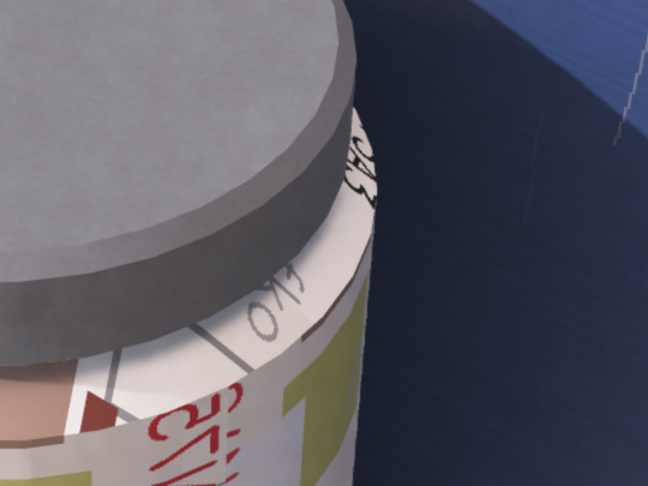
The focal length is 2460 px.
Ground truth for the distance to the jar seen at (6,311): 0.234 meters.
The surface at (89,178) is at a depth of 0.24 meters.
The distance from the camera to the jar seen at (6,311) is 0.234 meters.
